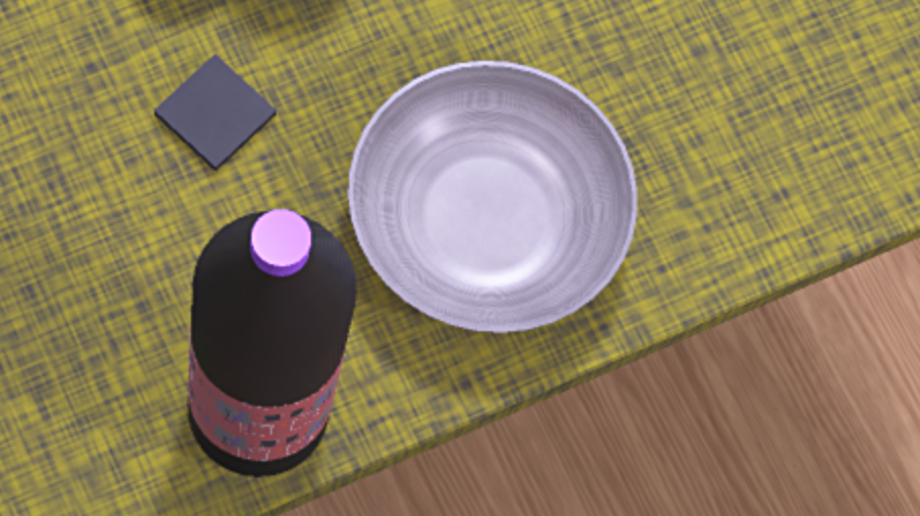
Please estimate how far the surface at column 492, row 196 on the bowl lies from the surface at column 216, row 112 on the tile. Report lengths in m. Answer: Approximately 0.18 m.
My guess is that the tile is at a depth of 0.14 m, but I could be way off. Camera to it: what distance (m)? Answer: Approximately 1.64 m.
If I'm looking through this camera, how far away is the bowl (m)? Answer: Approximately 1.63 m.
